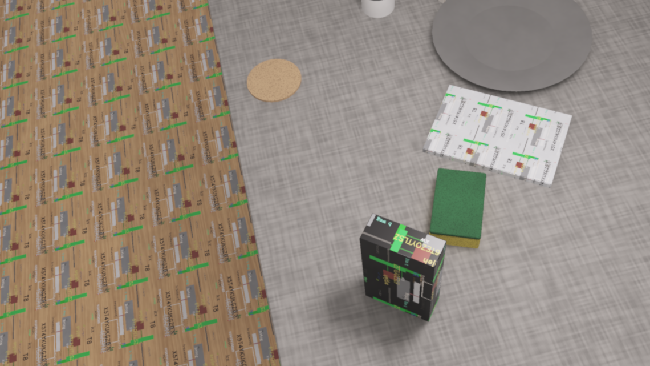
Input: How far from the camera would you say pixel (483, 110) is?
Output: ~41.9 inches
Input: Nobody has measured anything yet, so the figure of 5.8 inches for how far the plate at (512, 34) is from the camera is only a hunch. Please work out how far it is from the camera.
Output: ~45.4 inches
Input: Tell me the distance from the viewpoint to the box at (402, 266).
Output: ~31 inches
